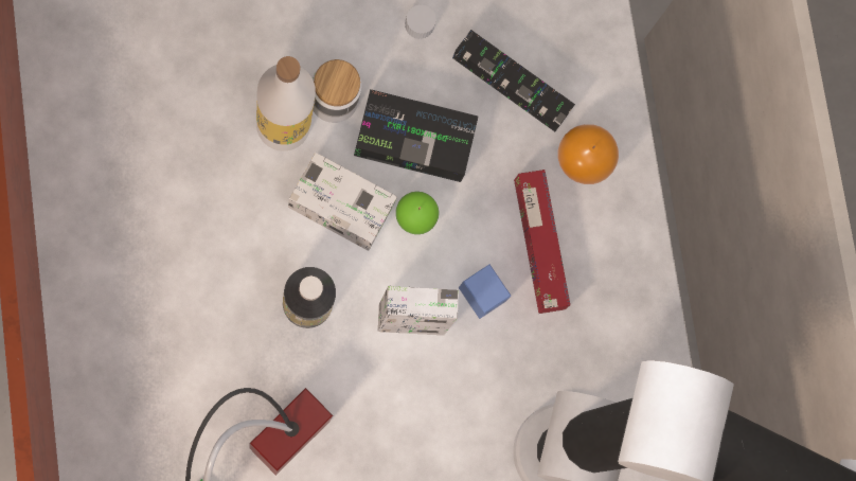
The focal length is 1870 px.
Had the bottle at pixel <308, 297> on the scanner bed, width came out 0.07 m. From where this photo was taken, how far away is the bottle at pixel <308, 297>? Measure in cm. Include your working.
Actual span = 7.0 cm (your figure)
Opposite edges: (283, 297), (335, 297)
Apparent span = 335 - 283 = 52 px
Depth = focal length * actual span / apparent span = 1870 * 7.0 / 52 = 251.7 cm
